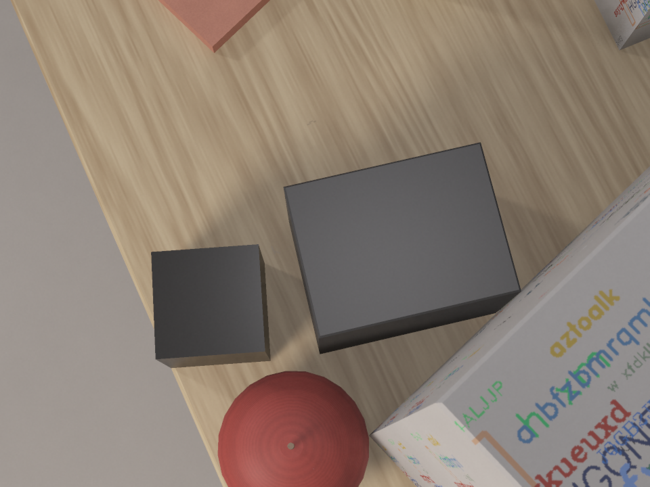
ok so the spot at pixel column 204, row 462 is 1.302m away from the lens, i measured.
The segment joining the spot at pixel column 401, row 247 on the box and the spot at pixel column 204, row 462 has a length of 0.872m.
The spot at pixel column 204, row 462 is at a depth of 1.302m.
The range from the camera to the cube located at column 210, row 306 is 0.512m.
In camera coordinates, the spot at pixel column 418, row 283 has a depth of 0.487m.
